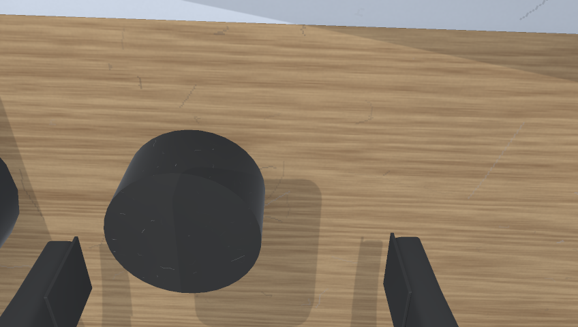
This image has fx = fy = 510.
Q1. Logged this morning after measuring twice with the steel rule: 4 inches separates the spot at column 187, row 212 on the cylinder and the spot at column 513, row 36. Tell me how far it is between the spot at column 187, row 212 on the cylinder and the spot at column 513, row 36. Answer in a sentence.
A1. No need to estimate: it's 4 inches.

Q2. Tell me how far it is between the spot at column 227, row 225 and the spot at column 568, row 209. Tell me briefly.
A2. Straight line: 4.5 inches.

